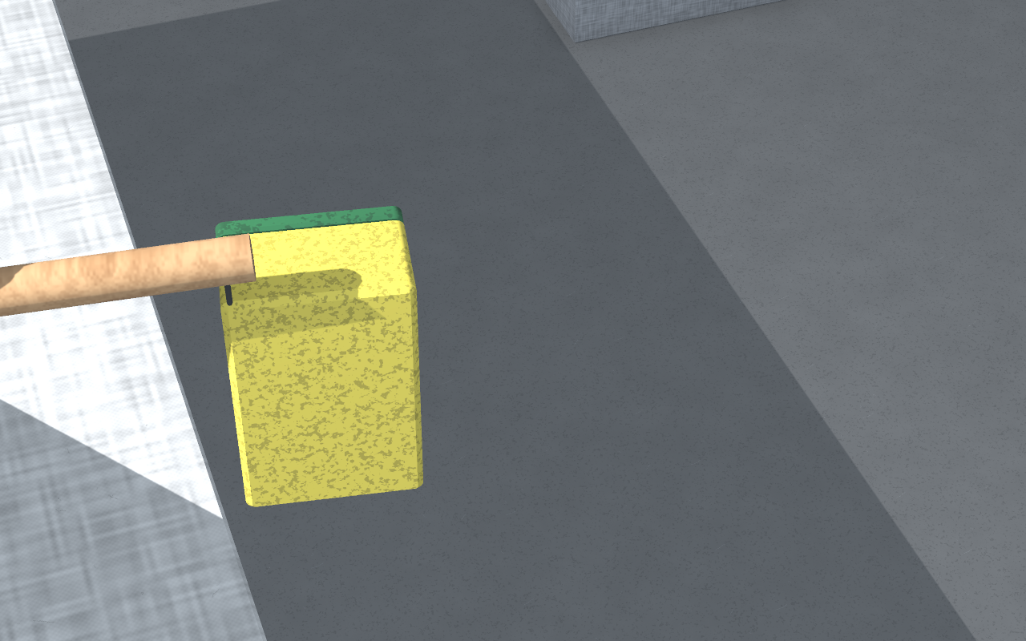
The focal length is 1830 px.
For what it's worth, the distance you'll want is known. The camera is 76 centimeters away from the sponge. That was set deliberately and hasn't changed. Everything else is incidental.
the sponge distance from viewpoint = 76 centimeters
